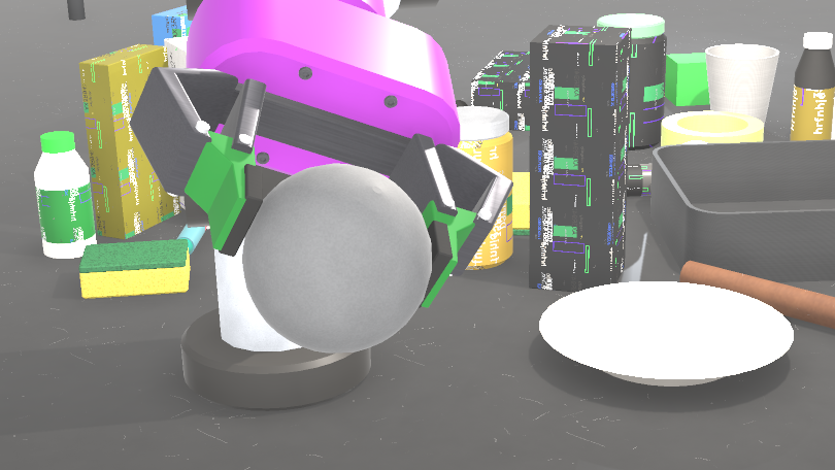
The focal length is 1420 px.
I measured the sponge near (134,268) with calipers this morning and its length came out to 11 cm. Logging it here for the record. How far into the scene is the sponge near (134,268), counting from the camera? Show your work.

Actual span ≈ 11.0 cm (given)
Endpoints: (81, 272), (189, 265)
Span in the image = √((189 - 81)² + (272 - 265)²) = 108 px
Depth = focal length · actual span / span in the image = 1420 · 11.0 / 108 = 144.6 cm
